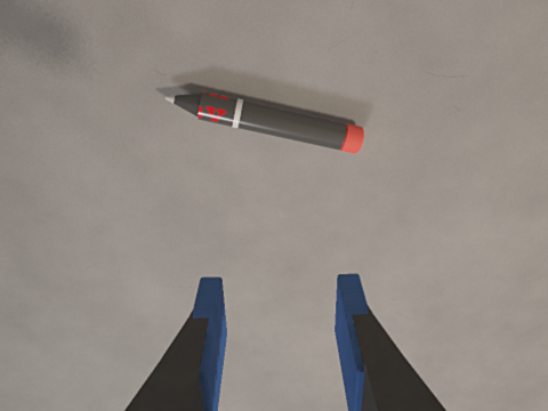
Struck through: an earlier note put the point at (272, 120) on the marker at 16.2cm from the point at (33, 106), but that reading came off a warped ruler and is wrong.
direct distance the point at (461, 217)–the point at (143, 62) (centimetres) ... 19.2
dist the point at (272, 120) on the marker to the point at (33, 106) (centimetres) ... 12
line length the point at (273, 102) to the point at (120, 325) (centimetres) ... 18.2
